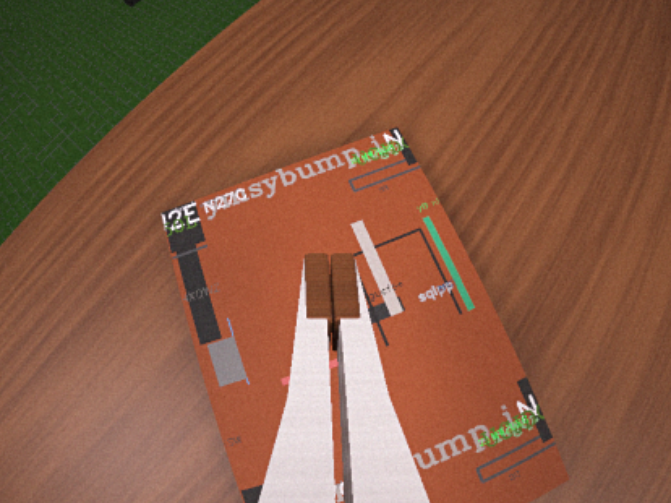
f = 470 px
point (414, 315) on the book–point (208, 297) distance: 0.116 m
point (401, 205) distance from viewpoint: 0.28 m
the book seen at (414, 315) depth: 0.255 m
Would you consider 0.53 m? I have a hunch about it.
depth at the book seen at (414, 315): 0.255 m
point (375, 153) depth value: 0.294 m
